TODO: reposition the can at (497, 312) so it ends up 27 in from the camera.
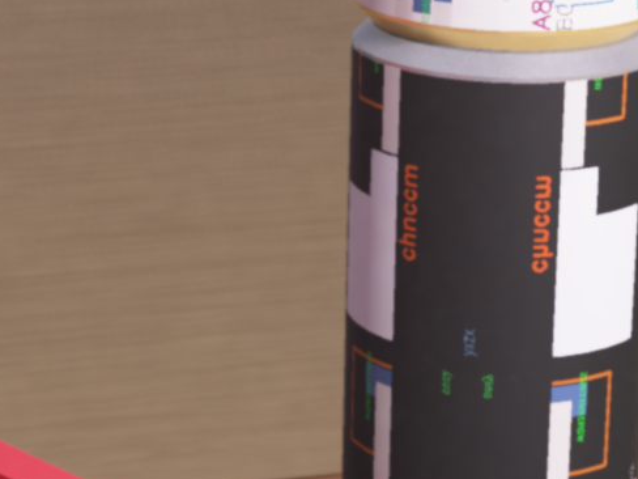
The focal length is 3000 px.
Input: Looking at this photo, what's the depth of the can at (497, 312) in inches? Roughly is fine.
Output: 25 in
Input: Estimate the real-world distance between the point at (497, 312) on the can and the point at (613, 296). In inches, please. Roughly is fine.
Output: 1 in
